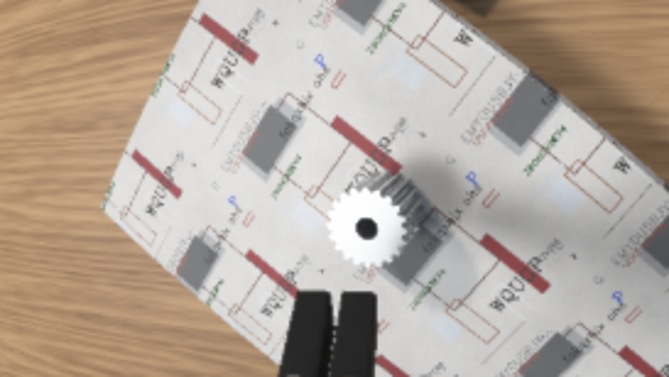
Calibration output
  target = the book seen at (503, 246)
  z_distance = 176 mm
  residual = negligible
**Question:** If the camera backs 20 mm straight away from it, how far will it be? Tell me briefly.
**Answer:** It works out to 196 mm.

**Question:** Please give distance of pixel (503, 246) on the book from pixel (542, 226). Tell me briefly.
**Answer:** 14 mm

